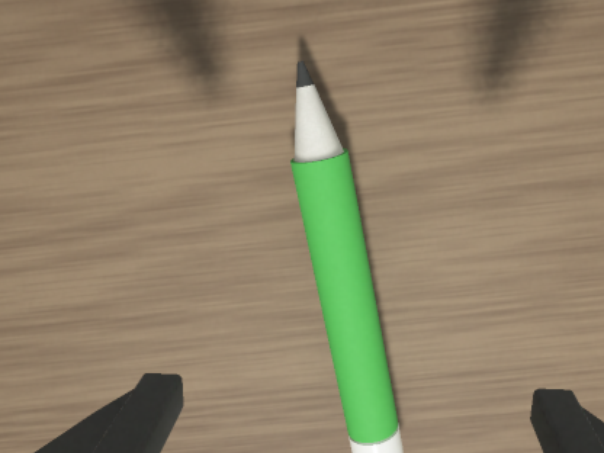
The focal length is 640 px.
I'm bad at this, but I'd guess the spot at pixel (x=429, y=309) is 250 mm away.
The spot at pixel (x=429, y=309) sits 196 mm from the camera.
